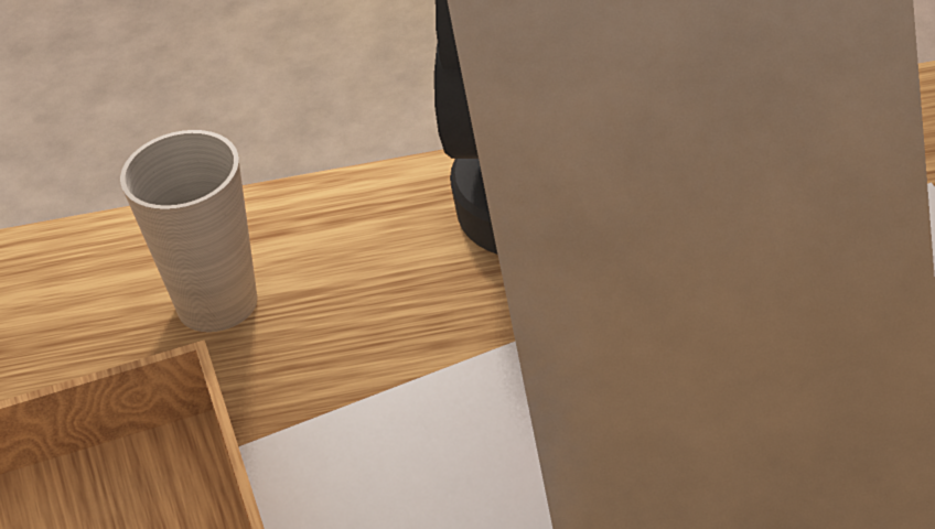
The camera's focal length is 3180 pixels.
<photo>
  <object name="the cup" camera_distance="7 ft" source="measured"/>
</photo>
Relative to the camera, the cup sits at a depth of 7 ft.
